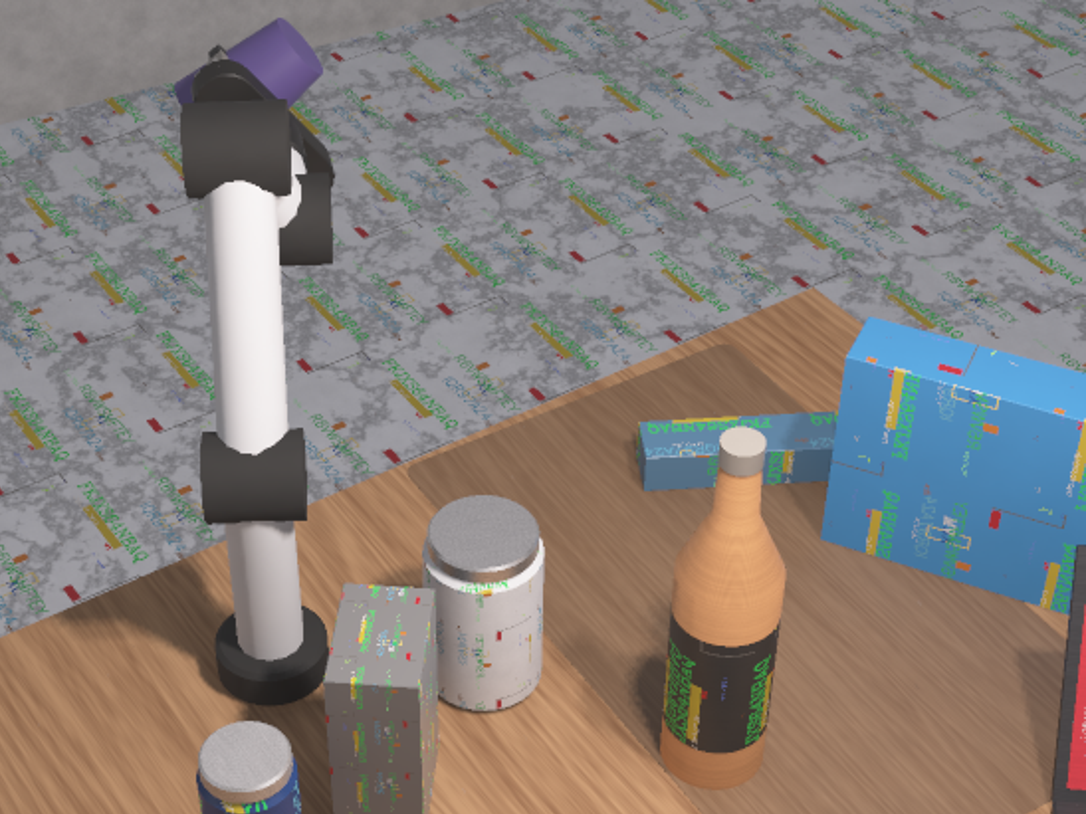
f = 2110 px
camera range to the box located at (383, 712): 142 cm.
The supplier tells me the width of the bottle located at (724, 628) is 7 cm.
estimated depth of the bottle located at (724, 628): 136 cm.
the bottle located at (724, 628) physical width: 7 cm.
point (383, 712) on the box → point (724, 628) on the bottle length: 22 cm.
